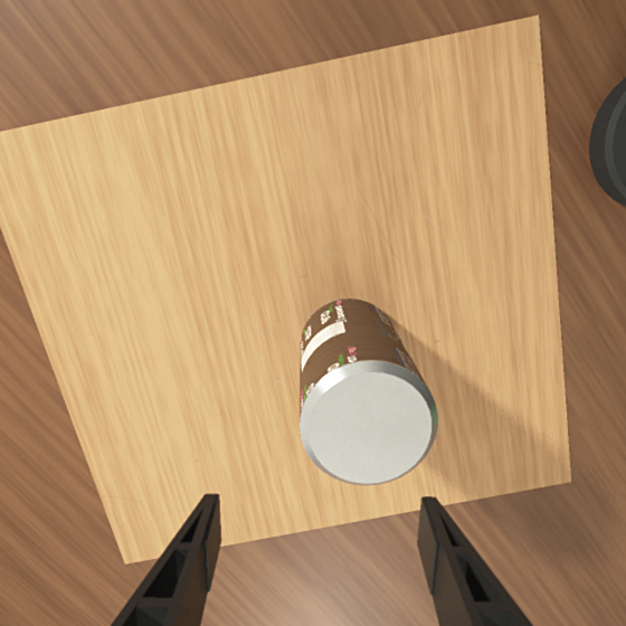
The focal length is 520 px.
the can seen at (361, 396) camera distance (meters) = 0.236
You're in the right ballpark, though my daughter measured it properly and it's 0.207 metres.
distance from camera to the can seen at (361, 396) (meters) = 0.207
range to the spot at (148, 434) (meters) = 0.328
